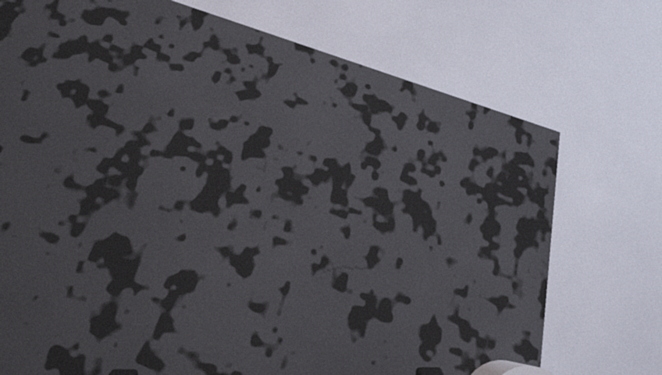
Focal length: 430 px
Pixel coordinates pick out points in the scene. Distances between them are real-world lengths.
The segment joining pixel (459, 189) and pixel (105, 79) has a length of 117 mm.
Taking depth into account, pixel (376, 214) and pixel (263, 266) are 39 mm apart.
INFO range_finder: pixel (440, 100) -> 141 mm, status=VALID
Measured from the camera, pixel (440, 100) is 141 mm away.
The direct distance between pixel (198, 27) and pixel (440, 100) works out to 79 mm.
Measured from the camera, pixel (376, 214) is 126 mm away.
